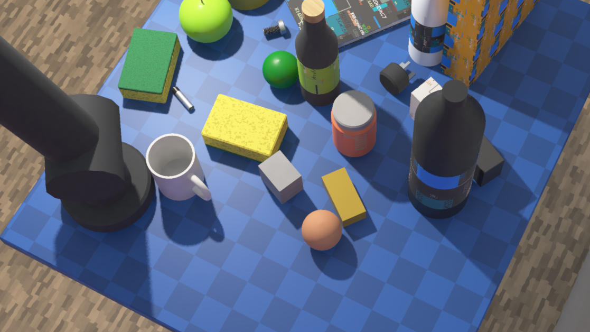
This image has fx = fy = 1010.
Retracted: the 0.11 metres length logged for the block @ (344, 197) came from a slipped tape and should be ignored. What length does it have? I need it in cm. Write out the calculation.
Distance from the camera ≈ 143.2 cm
Opposite edges: (332, 172), (355, 221)
Size in pixels = √((355 − 332)² + (221 − 172)²) = 54 px
Real size = distance from the camera × size in pixels / focal length = 143.2 × 54 / 1010 = 7.7 cm
